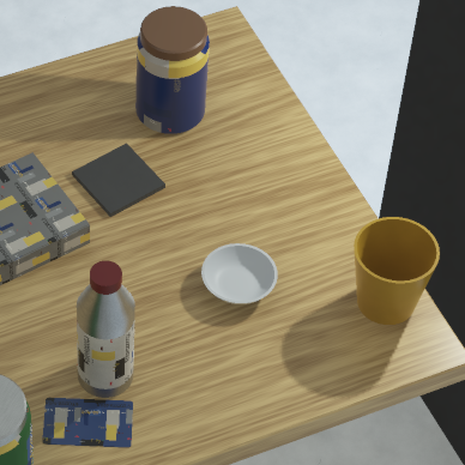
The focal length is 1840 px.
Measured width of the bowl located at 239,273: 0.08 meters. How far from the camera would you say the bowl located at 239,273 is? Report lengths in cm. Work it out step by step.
Real span = 8.0 cm (from the question)
Opposite edges: (201, 273), (277, 273)
Span in pixels = 277 - 201 = 76 px
Depth = focal length * real span / span in pixels = 1840 * 8.0 / 76 = 193.7 cm
